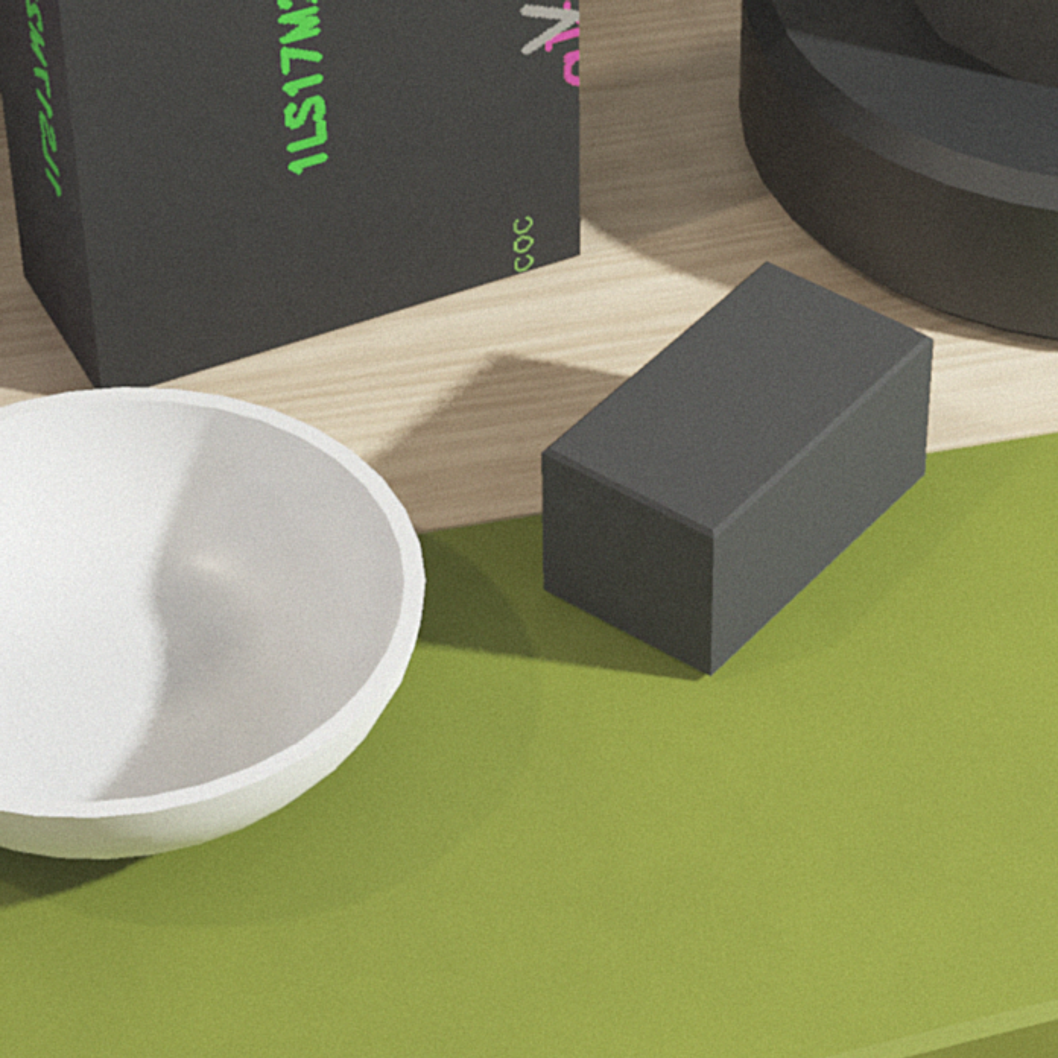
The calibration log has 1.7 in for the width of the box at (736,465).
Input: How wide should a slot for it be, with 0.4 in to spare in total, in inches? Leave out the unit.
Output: 2.1
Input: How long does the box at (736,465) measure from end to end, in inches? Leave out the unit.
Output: 2.6
